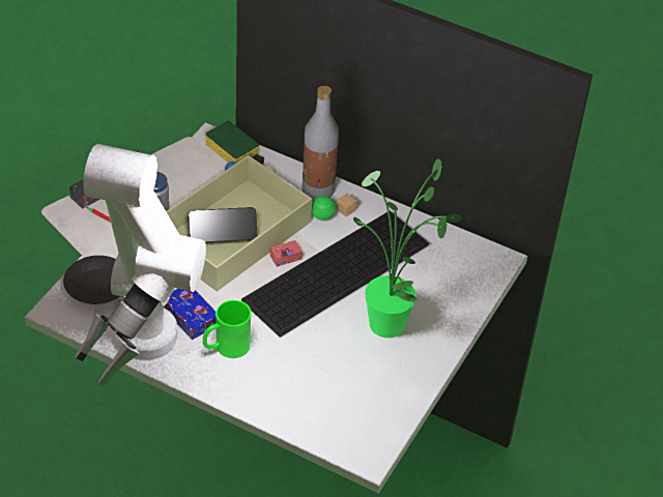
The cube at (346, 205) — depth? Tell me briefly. 3.55 m or so.
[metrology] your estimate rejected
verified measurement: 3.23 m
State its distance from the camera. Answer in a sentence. The camera is 3.23 m from the cube at (346, 205).
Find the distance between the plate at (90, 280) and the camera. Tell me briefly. 3.08 m.
